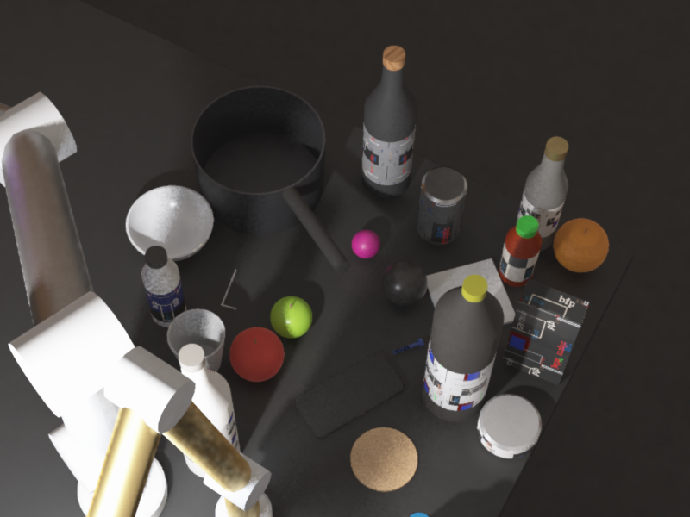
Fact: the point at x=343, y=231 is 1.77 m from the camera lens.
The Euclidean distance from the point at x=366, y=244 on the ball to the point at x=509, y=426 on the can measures 0.32 m.
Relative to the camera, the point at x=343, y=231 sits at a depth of 1.77 m.
